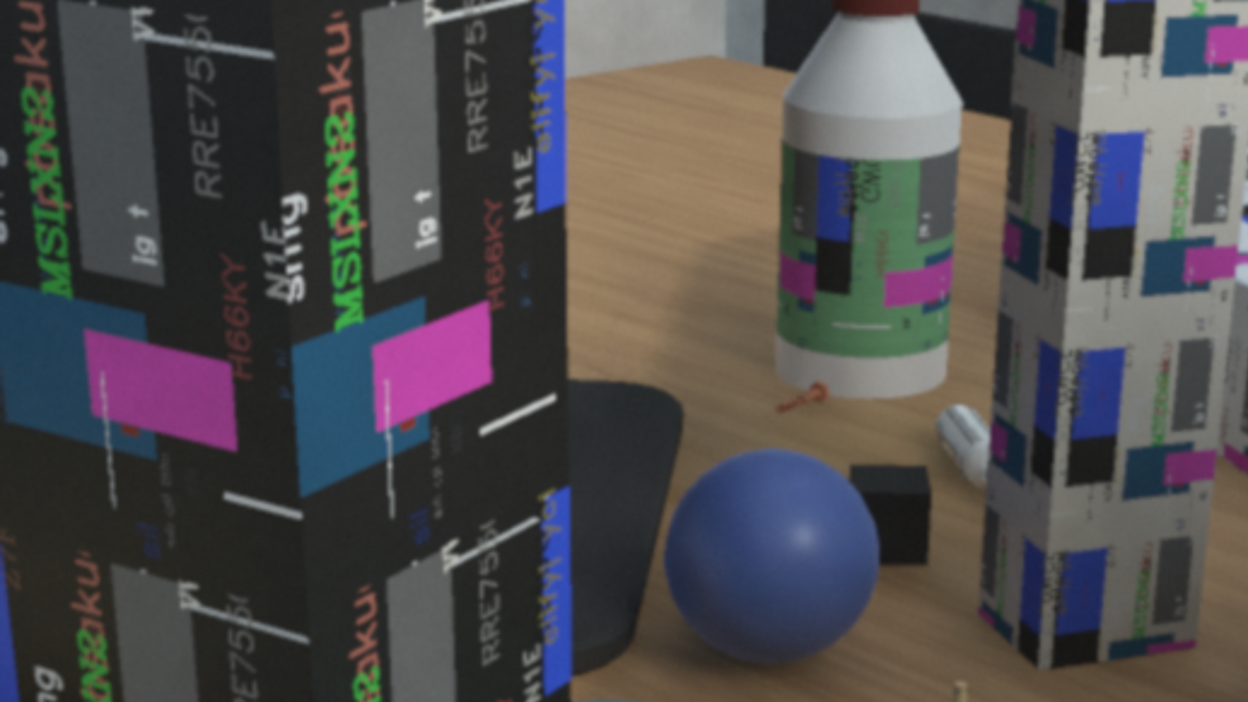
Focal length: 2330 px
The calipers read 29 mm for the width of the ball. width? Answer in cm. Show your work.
Actual size ≈ 2.9 cm (given)
Answer: 2.9 cm
